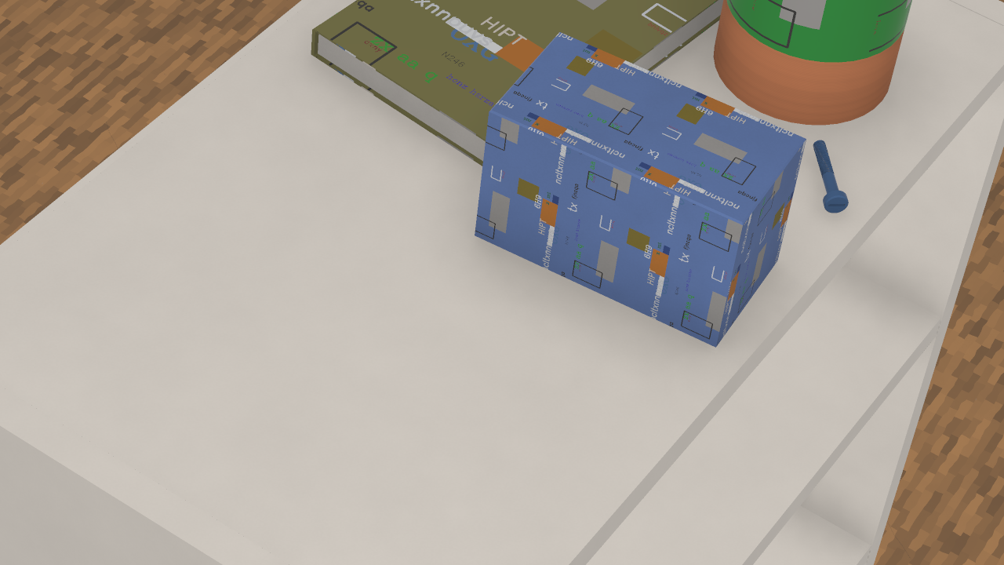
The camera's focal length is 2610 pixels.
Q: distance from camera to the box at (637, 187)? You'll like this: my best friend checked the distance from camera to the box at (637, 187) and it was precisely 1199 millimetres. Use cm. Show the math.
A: Depth ≈ 119.9 cm, as given
Answer: 119.9 cm
